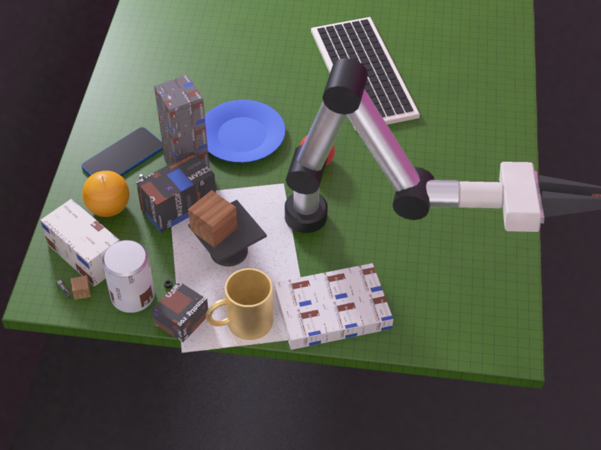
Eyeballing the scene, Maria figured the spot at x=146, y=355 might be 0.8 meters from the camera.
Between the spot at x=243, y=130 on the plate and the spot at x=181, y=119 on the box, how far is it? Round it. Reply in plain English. The spot at x=181, y=119 on the box and the spot at x=243, y=130 on the plate are 0.2 meters apart.
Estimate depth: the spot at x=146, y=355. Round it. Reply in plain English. Relative to the camera, the spot at x=146, y=355 sits at a depth of 2.6 meters.
